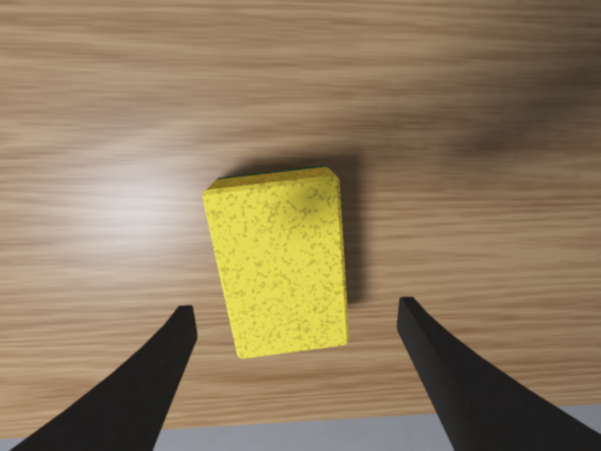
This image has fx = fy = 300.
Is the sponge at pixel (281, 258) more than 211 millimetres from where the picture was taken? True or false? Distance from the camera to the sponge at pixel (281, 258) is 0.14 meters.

False

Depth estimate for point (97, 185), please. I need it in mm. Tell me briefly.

Depth: 154 millimetres.

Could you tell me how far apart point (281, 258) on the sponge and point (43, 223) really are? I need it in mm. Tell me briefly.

128 millimetres

